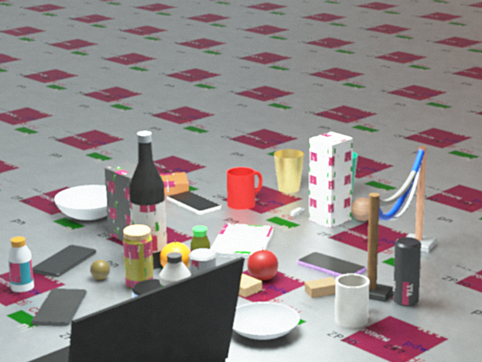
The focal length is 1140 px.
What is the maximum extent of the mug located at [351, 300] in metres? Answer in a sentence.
It's about 0.11 m long.
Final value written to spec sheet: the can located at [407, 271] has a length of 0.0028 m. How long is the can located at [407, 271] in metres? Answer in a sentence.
Roughly 0.14 m. The 0.0028 m figure must have the wrong number or unit.
